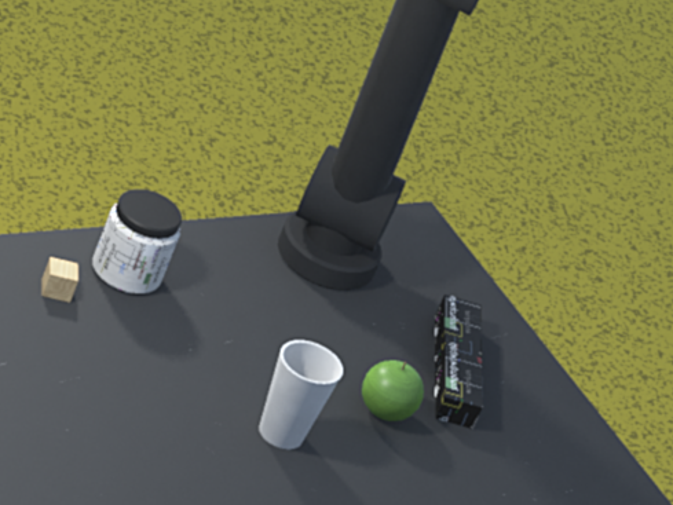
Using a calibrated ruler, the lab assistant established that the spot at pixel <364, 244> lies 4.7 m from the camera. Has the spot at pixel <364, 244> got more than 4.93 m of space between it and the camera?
No
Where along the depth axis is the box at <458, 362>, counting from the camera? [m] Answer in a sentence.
The range from the camera to the box at <458, 362> is 4.64 m.
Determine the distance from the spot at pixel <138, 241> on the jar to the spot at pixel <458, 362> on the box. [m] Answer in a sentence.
The straight-line distance between the spot at pixel <138, 241> on the jar and the spot at pixel <458, 362> on the box is 0.38 m.
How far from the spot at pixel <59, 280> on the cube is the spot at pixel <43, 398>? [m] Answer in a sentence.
The 3D distance between the spot at pixel <59, 280> on the cube and the spot at pixel <43, 398> comes to 0.18 m.
